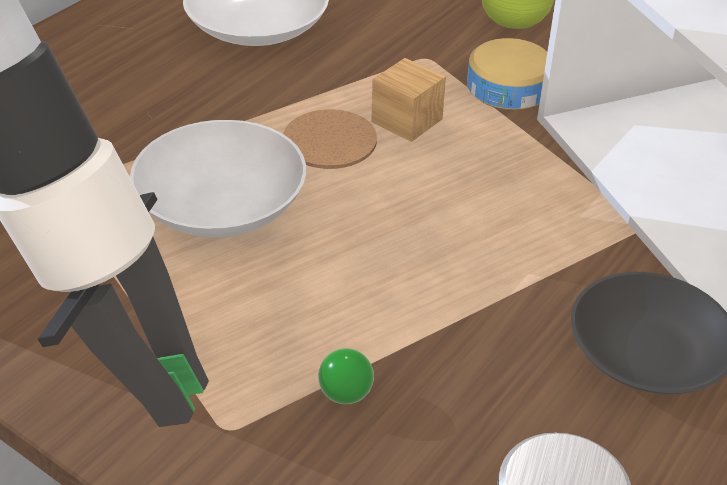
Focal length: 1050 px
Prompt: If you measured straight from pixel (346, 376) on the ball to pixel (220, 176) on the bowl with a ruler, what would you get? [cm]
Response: 28.5 centimeters

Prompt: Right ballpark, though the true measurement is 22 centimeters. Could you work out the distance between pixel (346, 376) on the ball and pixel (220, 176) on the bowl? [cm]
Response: 22 centimeters

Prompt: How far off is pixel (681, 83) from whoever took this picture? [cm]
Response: 80.8 centimeters

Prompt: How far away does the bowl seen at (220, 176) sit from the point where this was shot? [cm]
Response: 72.5 centimeters

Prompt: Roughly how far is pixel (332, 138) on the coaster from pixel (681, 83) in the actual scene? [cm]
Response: 27.6 centimeters

